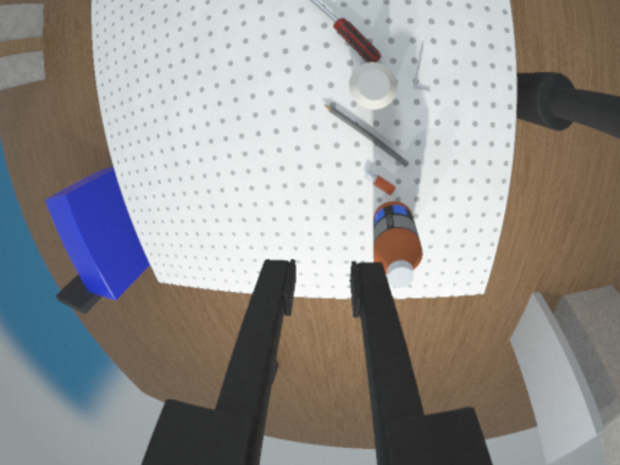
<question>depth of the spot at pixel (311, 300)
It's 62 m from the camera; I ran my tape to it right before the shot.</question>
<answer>About 62.3 in, going by the photo. Is 62 m a typo?</answer>
